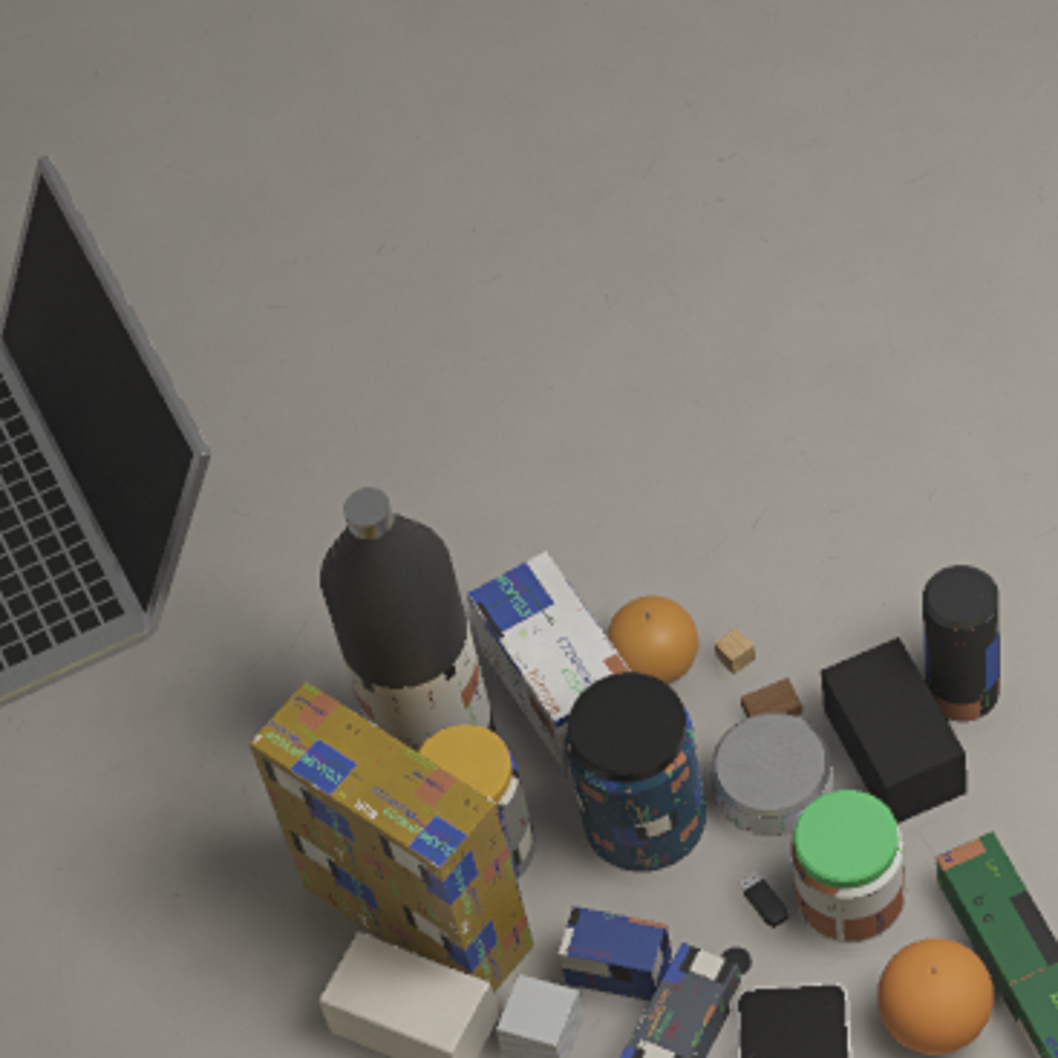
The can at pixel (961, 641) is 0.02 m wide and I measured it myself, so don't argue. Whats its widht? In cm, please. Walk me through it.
True span ≈ 2.0 cm (from the question)
Answer: 2.0 cm
